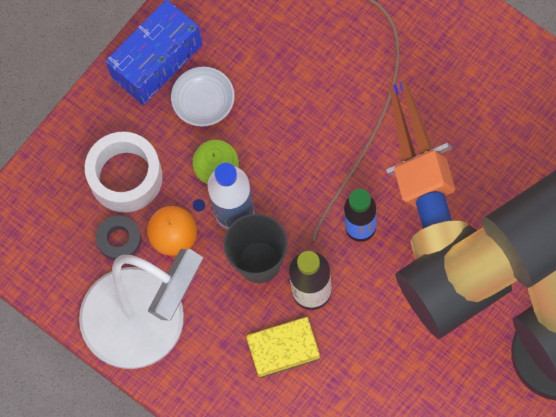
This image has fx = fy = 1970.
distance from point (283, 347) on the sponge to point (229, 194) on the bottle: 0.23m
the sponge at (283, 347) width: 0.06m
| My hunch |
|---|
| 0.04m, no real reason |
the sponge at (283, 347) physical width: 0.06m
